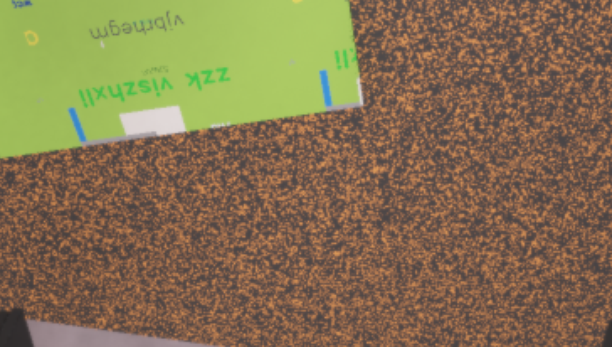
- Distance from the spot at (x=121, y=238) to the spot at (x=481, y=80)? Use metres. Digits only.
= 0.177
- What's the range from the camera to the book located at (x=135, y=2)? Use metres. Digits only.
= 0.279
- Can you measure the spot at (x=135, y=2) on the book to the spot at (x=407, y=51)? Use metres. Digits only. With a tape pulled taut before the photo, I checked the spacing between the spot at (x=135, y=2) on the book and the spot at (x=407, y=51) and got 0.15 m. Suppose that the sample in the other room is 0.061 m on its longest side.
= 0.15
